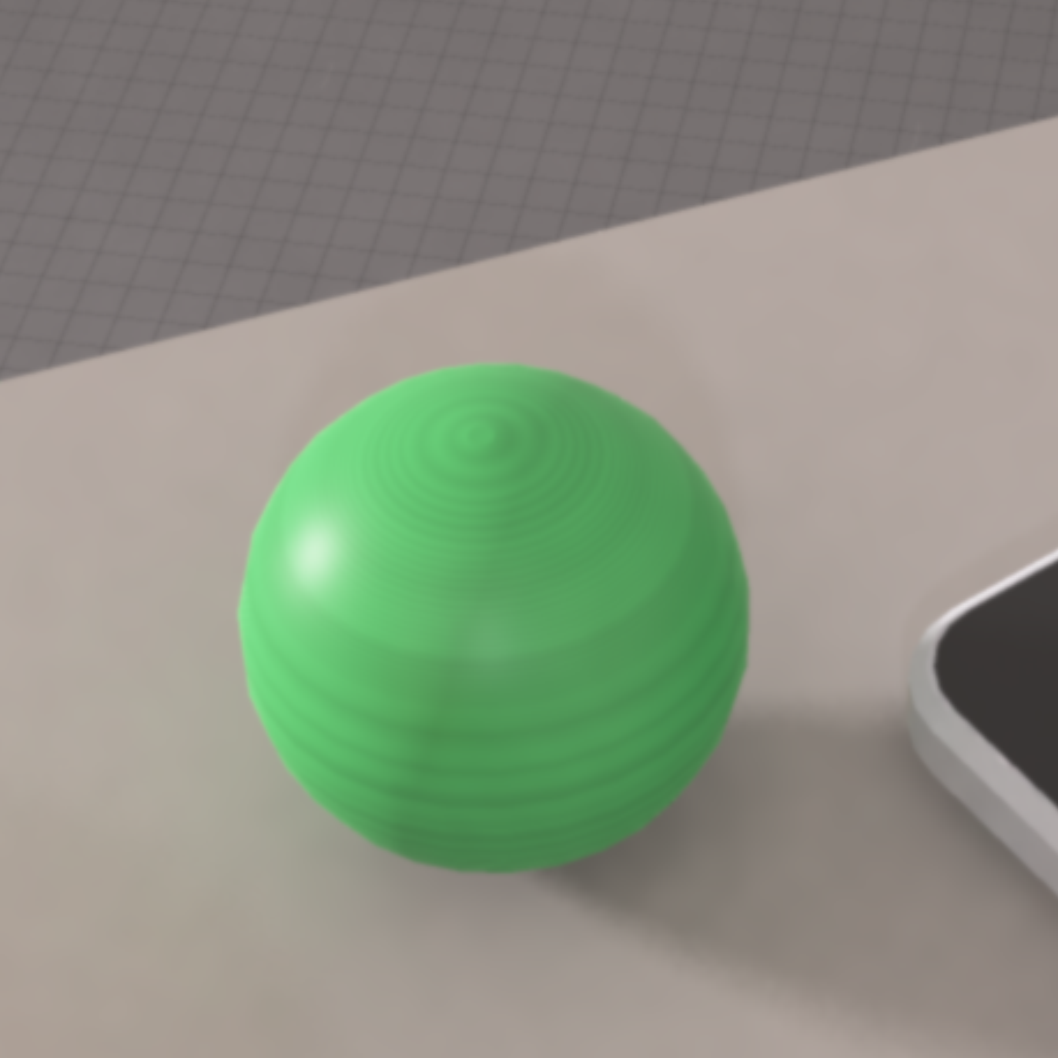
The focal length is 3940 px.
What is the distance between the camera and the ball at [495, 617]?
approximately 11.4 inches
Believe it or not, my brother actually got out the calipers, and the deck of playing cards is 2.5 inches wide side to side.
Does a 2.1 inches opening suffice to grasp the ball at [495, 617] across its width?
yes
